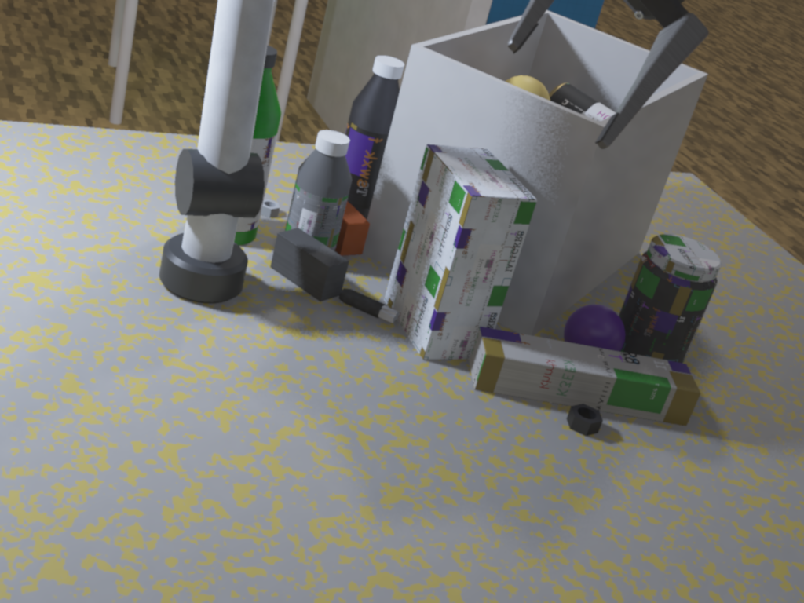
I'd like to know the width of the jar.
7.1 centimetres
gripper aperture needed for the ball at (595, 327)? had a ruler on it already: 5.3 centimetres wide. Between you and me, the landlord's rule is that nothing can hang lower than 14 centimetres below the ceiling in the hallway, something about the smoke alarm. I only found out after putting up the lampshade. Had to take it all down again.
5.3 centimetres
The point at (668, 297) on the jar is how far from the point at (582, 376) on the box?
13 centimetres
